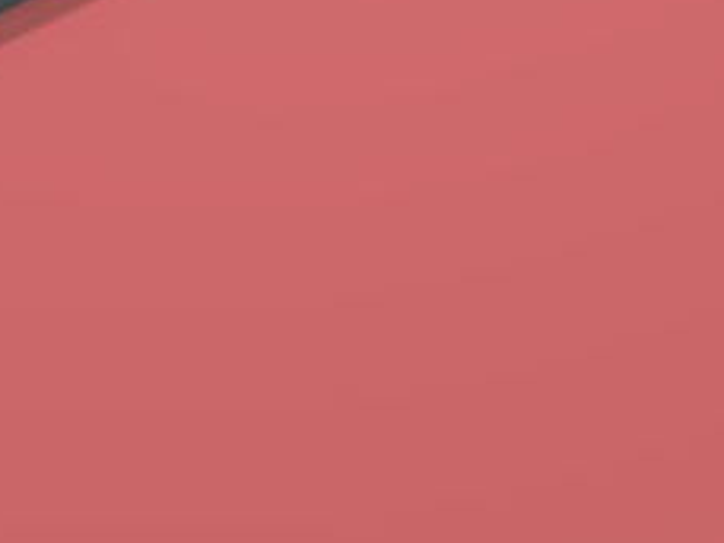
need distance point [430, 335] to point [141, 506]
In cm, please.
~3.8 cm

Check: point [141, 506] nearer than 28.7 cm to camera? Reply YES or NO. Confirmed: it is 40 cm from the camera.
NO

